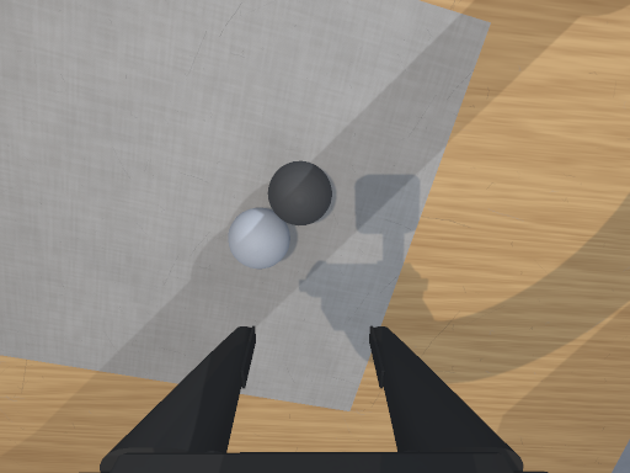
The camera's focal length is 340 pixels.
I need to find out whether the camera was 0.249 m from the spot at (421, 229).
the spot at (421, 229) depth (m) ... 0.266
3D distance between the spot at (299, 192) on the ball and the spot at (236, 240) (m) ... 0.052
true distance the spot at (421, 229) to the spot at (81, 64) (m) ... 0.258
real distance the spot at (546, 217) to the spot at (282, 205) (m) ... 0.208
